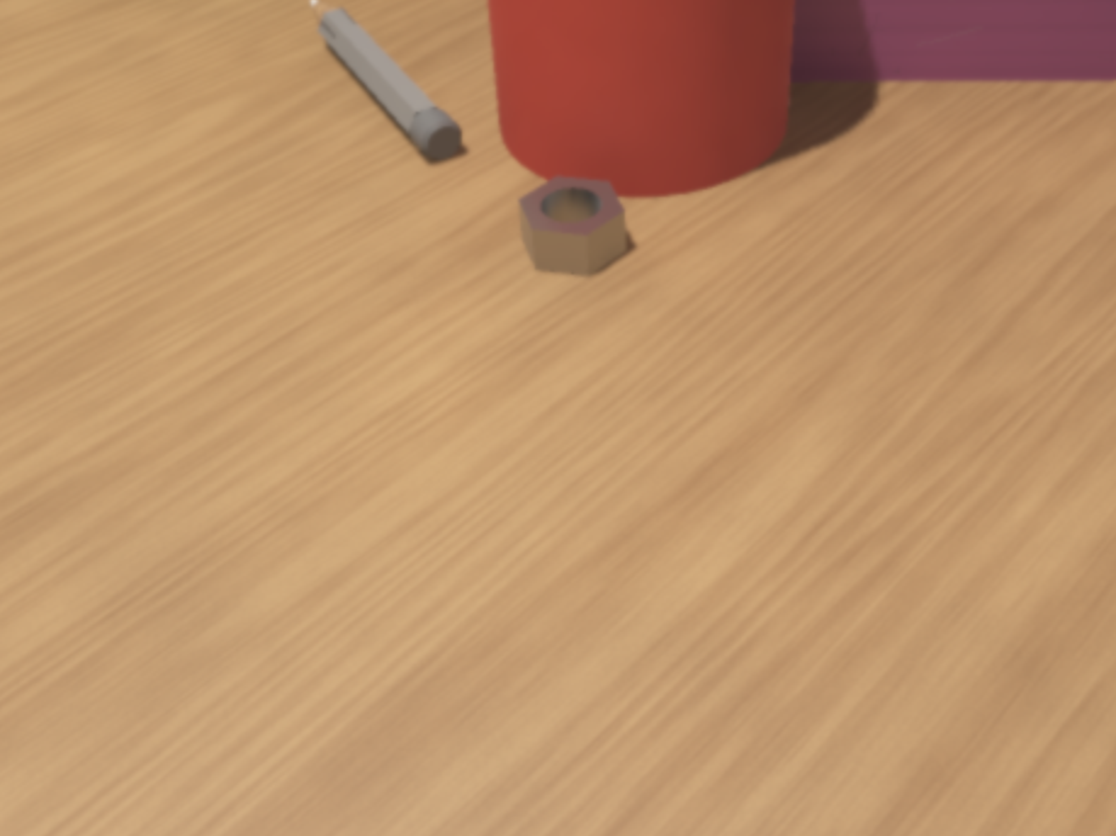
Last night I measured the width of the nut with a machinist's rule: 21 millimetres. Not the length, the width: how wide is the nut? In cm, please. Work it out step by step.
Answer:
Real size = 2.1 cm (your figure)
So the width is 2.1 cm.
